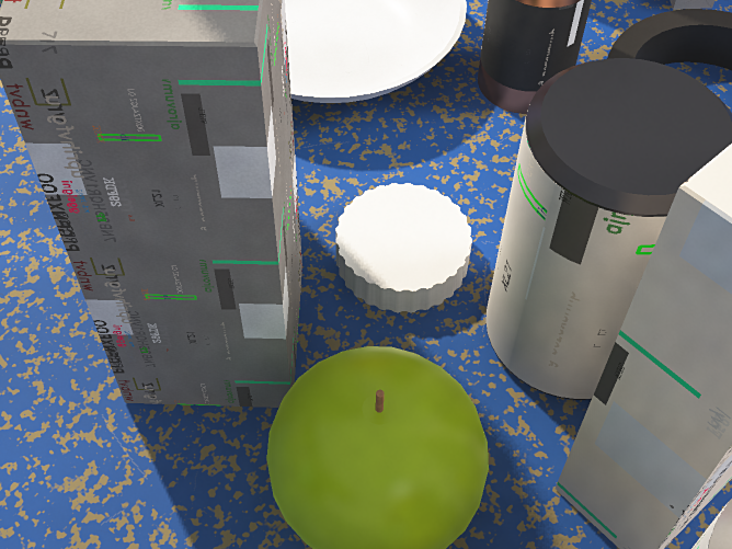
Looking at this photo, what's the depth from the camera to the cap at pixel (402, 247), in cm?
41.1 centimeters
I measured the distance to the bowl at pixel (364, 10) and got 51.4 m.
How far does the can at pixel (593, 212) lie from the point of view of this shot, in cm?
29.7 centimeters
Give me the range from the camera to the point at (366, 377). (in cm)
31.8 centimeters
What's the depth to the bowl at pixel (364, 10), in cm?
I think there's been a mix-up: it looks like 51.4 centimeters, not 51.4 m.
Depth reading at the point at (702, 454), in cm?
28.3 centimeters
